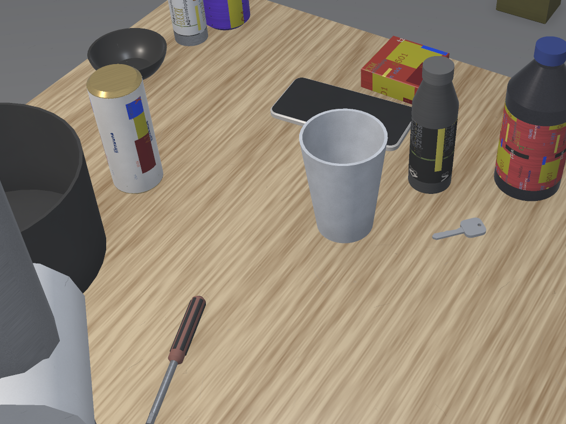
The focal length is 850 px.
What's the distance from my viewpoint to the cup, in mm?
775 mm

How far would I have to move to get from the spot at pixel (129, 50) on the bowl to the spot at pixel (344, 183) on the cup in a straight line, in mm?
435 mm

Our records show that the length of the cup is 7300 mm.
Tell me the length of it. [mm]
That 7300 mm doesn't fit this picture. I'd estimate 129 mm.

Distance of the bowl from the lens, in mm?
1067 mm

